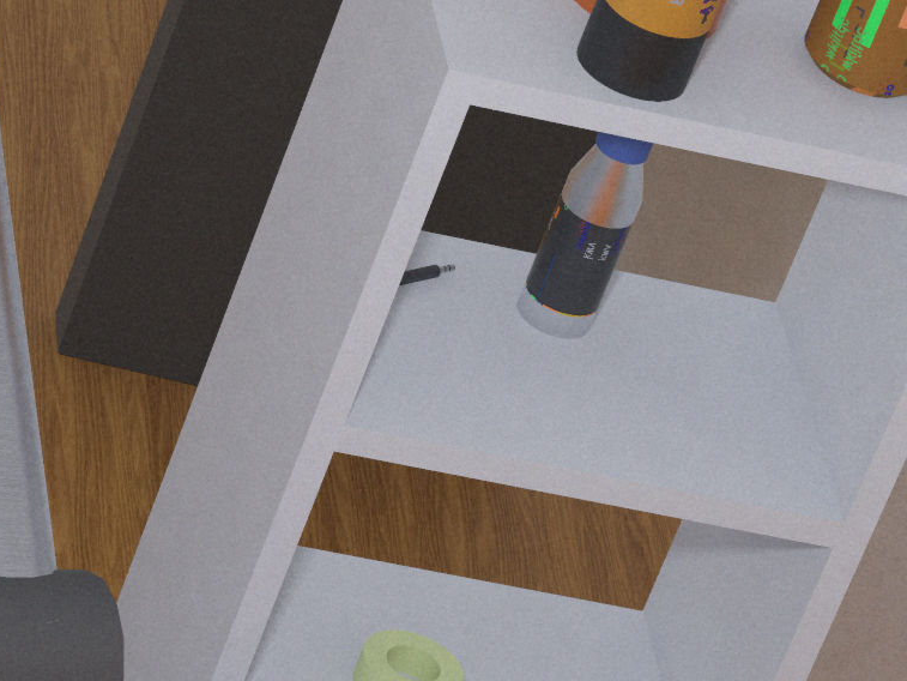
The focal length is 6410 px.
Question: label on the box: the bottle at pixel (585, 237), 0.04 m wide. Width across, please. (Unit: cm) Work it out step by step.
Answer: True size ≈ 4.0 cm (your figure)
Answer: 4.0 cm
